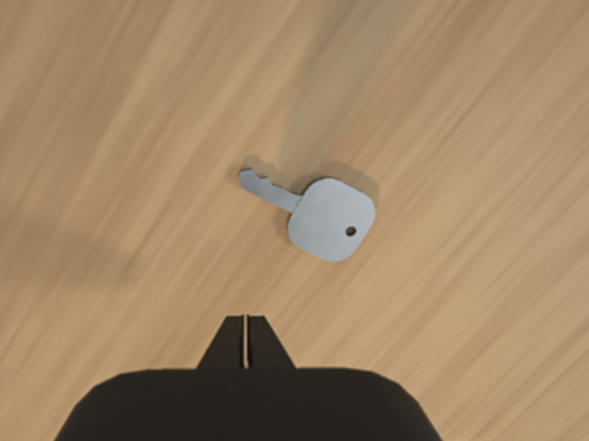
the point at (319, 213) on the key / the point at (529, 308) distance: 10cm
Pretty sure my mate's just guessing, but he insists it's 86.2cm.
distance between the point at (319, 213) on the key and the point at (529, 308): 10cm
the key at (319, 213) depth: 15.6cm
